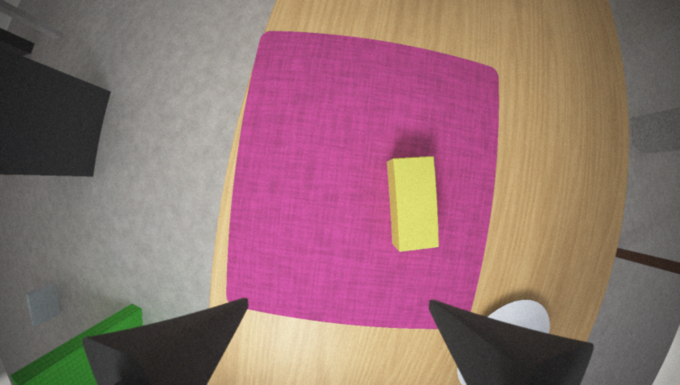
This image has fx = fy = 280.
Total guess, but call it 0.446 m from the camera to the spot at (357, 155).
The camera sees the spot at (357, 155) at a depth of 0.403 m.
